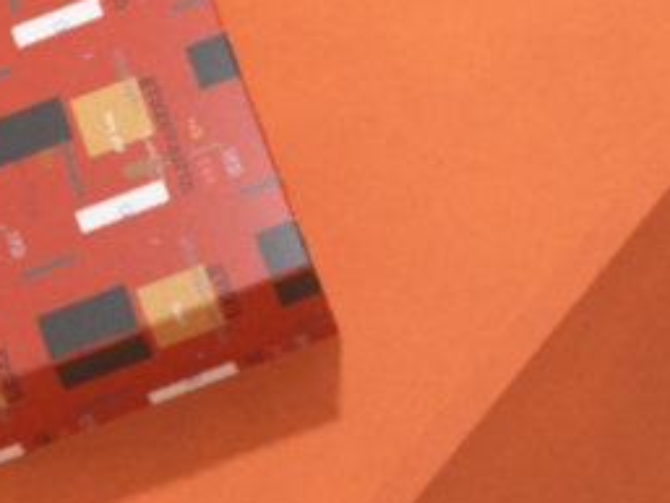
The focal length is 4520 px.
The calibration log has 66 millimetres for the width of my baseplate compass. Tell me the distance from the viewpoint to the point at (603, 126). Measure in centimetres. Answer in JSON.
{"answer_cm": 109.2}
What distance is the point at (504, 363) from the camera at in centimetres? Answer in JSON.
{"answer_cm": 106.7}
